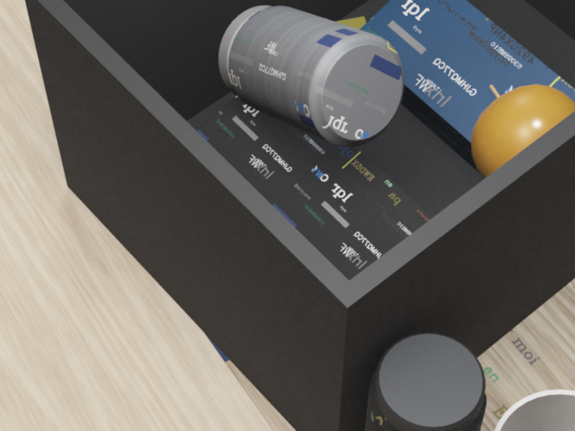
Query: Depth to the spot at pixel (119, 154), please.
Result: The range from the camera to the spot at pixel (119, 154) is 35.9 inches.
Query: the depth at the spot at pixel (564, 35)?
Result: The camera is separated from the spot at pixel (564, 35) by 44.7 inches.
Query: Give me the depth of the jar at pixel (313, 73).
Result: Relative to the camera, the jar at pixel (313, 73) sits at a depth of 33.9 inches.
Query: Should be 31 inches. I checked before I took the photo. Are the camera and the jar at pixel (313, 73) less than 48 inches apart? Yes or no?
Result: yes
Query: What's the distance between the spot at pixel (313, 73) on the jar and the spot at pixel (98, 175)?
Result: Between the spot at pixel (313, 73) on the jar and the spot at pixel (98, 175), the distance is 7.1 inches.
